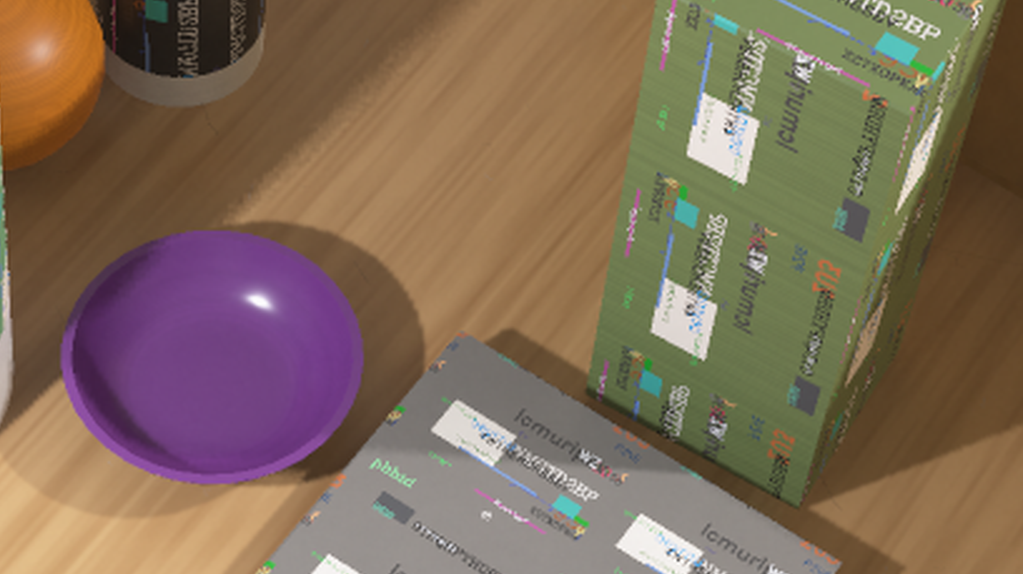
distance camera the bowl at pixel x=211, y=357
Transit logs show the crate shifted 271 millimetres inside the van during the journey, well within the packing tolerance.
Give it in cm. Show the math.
True size ≈ 8.6 cm
Endpoints: (63, 357), (362, 357)
Apparent size = 362 - 63 = 299 px
Focal length ≈ 3390 px
Distance from the camera = focal length · true size / apparent size = 3390 · 8.6 / 299 = 97.5 cm
